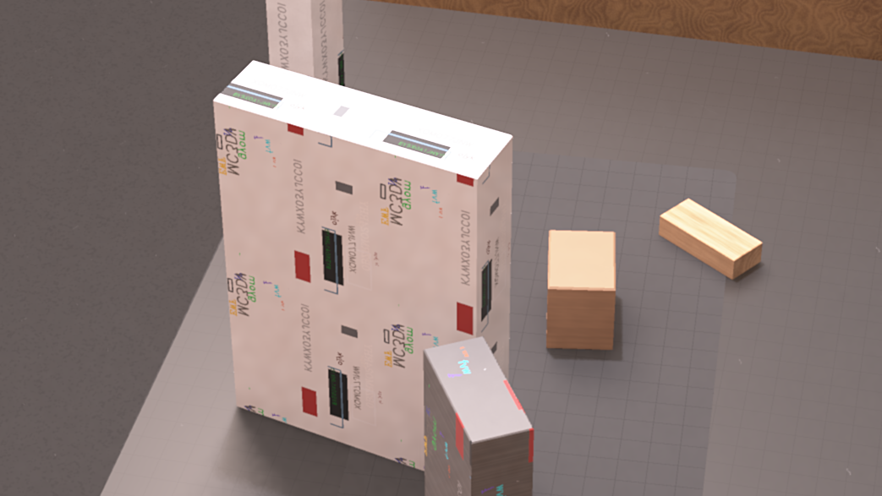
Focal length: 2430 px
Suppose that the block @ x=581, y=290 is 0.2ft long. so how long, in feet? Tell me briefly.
It's 0.2ft long.
